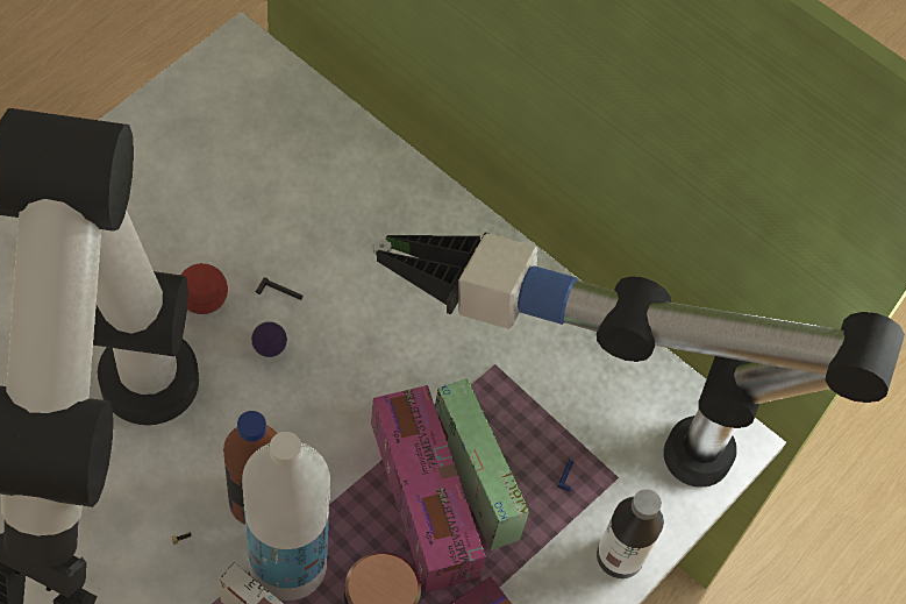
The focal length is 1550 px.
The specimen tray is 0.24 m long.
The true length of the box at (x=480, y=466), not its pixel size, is 0.19 m.
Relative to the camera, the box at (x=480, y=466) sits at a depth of 1.73 m.
